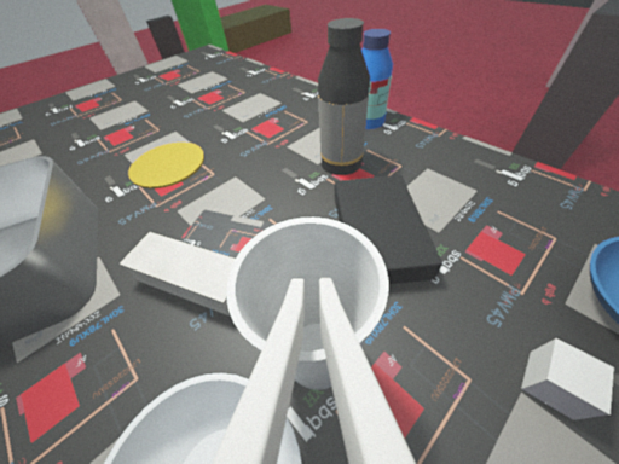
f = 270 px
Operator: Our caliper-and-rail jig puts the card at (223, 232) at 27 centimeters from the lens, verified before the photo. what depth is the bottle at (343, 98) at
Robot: 24.7 centimeters
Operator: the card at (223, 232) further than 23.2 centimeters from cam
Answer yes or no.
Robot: yes
